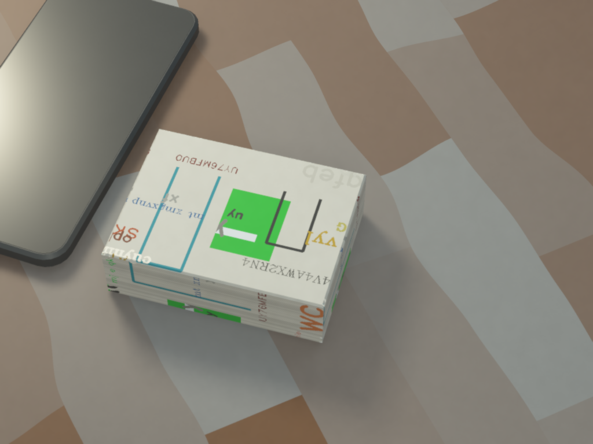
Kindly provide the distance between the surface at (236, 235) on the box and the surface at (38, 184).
9.4 centimeters

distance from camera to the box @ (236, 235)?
48.8 centimeters

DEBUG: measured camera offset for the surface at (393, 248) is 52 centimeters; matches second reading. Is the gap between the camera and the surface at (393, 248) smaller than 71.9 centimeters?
yes

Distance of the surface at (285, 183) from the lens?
50.6 centimeters

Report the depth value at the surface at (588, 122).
56.2 centimeters

